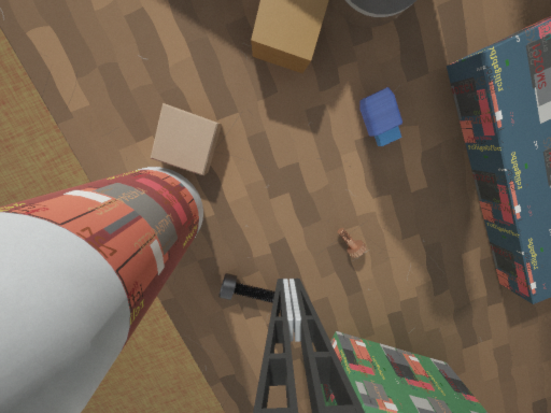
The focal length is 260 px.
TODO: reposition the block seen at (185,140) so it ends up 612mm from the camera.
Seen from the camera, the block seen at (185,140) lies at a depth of 164mm.
